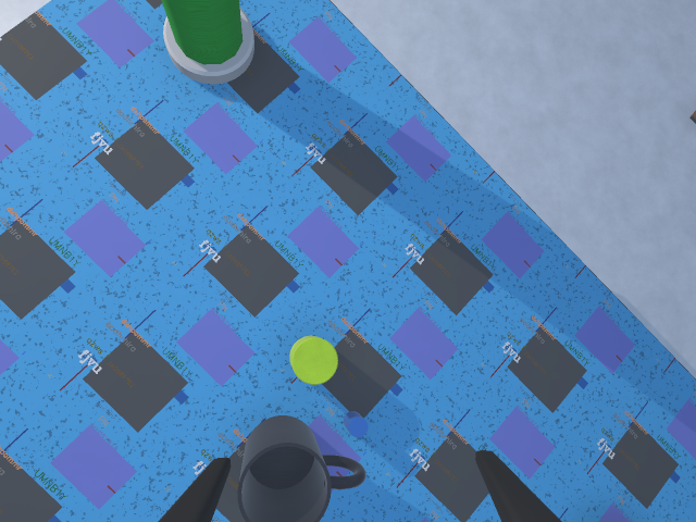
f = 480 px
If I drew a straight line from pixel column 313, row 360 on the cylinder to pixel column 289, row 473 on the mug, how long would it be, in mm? 122 mm
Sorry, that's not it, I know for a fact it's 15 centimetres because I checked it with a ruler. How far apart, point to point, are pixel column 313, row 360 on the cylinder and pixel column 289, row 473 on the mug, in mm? 150 mm
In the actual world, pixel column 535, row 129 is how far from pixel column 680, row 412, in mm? 1083 mm
